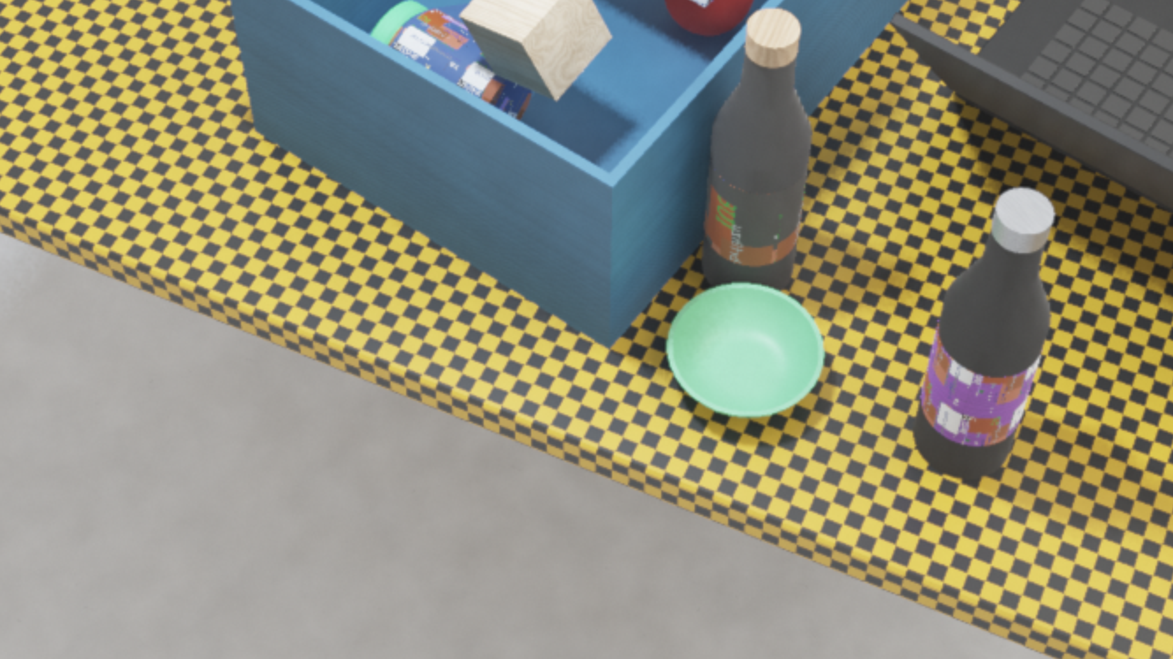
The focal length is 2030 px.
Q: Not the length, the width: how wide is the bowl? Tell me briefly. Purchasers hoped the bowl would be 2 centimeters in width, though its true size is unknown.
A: The bowl measures 9 centimeters across.
